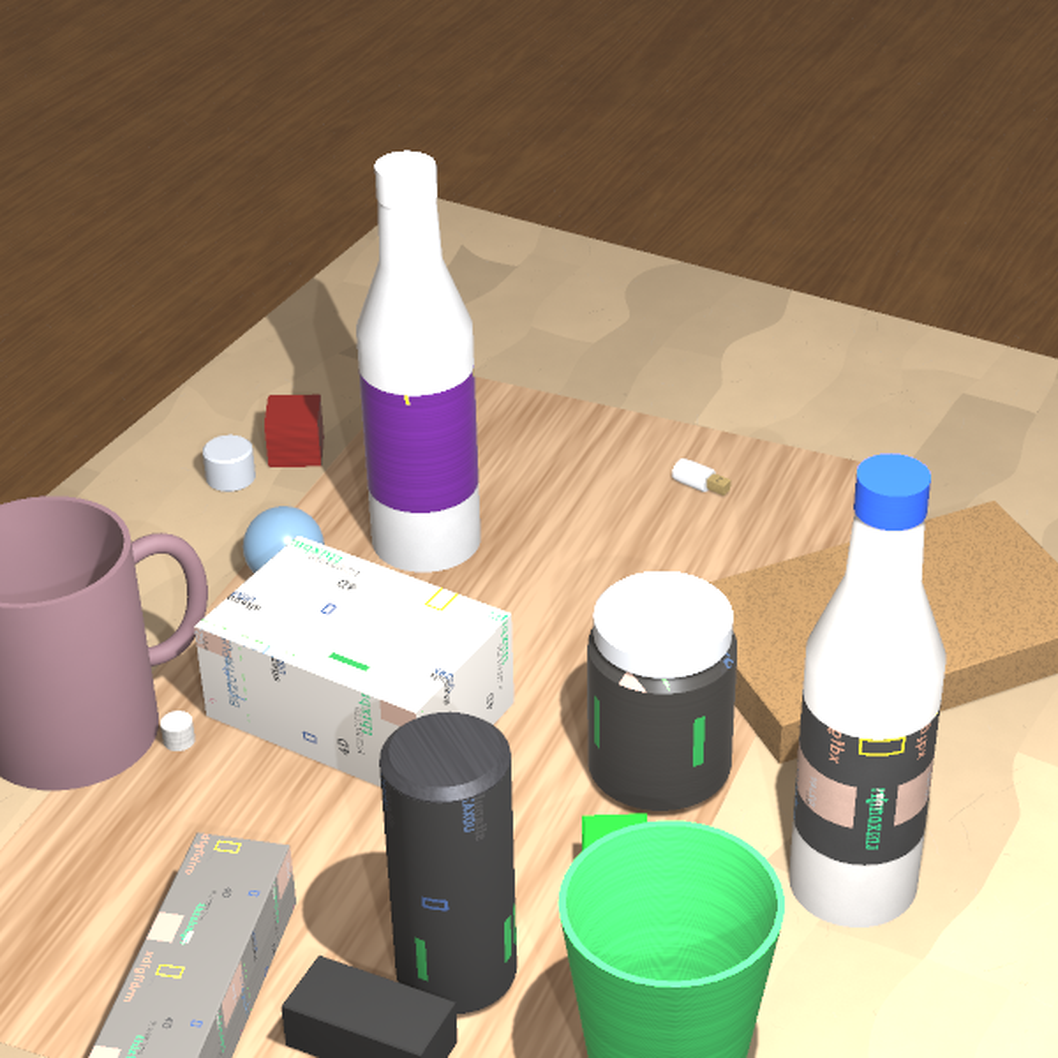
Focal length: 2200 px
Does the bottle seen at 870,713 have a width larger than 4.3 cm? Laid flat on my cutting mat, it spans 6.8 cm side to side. yes
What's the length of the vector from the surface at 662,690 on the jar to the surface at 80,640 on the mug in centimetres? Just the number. 31.3
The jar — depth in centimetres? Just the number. 117.1
